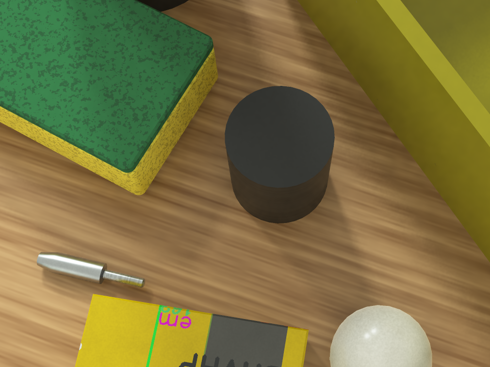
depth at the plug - 35.1 cm
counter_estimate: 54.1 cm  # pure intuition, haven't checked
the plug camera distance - 35.1 cm
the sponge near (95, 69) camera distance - 35.3 cm
